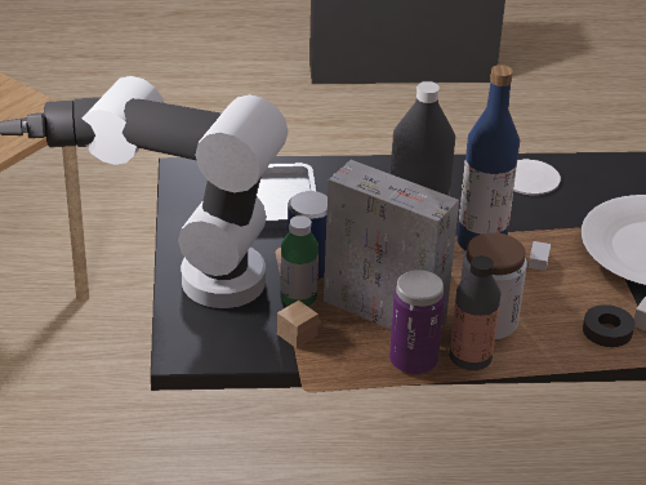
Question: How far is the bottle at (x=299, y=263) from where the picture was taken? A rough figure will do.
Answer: 2.1 m.

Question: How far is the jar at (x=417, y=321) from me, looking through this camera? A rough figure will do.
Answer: 2 m.

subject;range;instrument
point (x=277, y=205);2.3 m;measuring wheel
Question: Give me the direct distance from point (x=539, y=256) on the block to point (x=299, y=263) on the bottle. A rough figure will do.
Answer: 0.4 m.

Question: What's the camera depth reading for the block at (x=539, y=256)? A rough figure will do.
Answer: 2.2 m.

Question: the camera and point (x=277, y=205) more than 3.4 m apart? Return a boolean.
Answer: False

